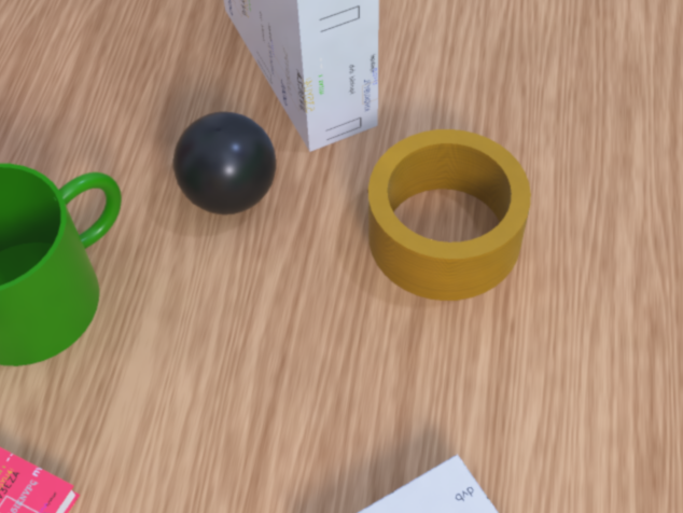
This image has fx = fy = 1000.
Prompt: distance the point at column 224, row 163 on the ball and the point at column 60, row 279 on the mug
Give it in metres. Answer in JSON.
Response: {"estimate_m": 0.122}

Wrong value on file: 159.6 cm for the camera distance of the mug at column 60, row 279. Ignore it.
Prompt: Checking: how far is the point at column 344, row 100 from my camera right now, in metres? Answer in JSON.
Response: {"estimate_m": 0.671}

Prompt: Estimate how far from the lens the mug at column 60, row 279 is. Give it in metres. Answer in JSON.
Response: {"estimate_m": 0.574}

